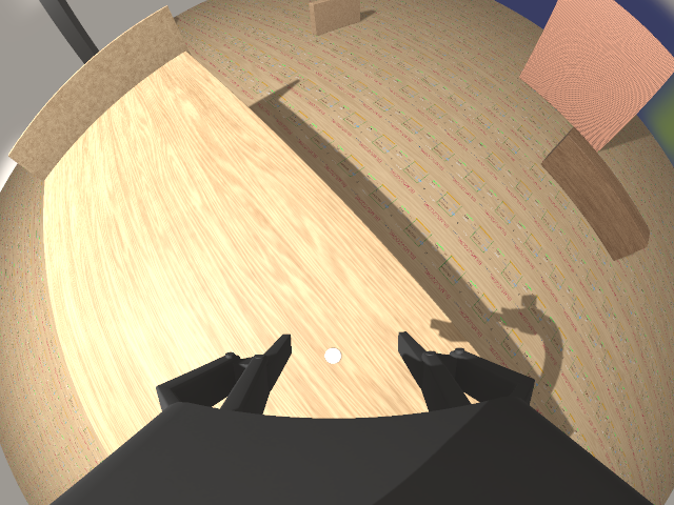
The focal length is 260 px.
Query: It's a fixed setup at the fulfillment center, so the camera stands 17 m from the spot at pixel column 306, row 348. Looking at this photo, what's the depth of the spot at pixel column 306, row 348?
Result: Roughly 0.392 m. The 17 m figure must have the wrong number or unit.
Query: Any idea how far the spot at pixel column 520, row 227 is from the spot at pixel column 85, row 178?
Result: ~1.767 m
